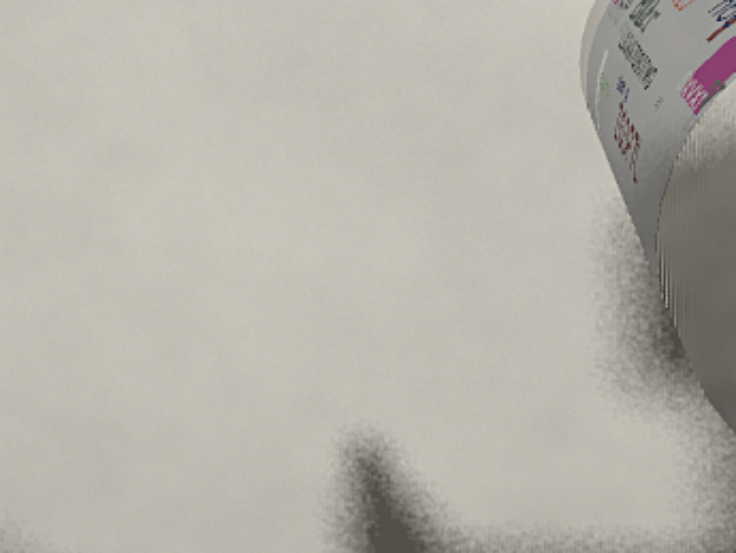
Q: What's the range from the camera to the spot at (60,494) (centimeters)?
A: The spot at (60,494) is at a depth of 29.5cm.
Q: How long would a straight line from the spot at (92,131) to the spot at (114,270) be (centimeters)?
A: As the crow flies, the spot at (92,131) to the spot at (114,270) is 3.6cm.
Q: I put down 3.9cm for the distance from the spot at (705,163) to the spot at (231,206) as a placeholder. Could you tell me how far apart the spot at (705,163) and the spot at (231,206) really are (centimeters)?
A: The direct distance between the spot at (705,163) and the spot at (231,206) works out to 14.7cm.
